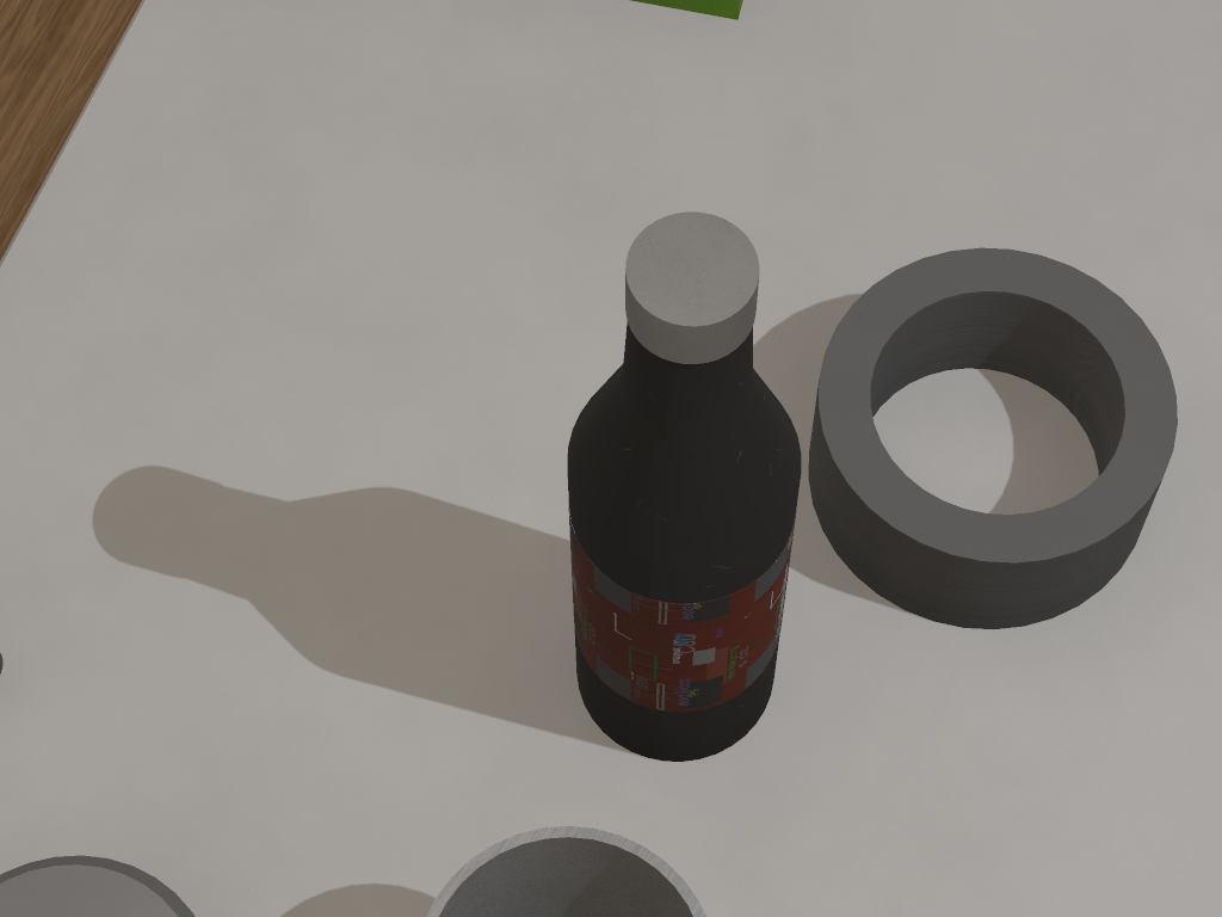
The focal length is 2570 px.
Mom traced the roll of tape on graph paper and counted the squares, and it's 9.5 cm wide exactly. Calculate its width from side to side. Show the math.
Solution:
Actual size = 9.5 cm (from the question)
So the width is 9.5 cm.
